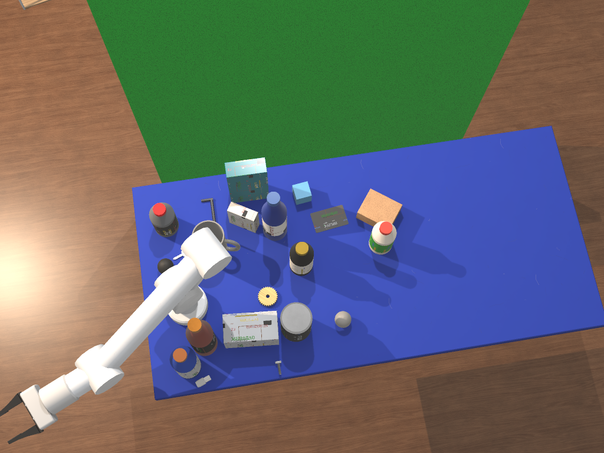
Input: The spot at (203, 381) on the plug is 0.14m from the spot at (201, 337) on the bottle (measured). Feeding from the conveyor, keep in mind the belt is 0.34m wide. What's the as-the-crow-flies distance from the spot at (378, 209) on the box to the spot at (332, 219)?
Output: Approx. 0.09m.
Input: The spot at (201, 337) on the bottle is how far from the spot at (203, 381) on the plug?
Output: 0.14m.
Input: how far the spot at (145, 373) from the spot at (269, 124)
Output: Approx. 0.77m.
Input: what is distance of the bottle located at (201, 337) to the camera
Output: Approx. 1.43m.
